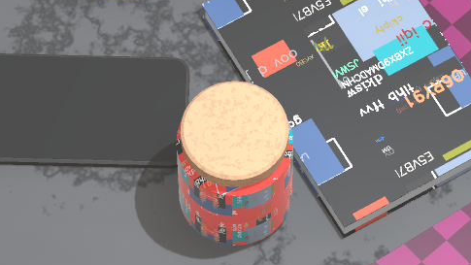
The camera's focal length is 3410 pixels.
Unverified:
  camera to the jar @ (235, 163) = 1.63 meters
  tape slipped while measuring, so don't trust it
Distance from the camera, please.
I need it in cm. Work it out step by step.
Physical size ≈ 7.2 cm
Edge pixels: (178, 163), (292, 163)
Size in pixels = 292 - 178 = 114 px
Depth = focal length × physical size / size in pixels = 3410 × 7.2 / 114 = 215.4 cm
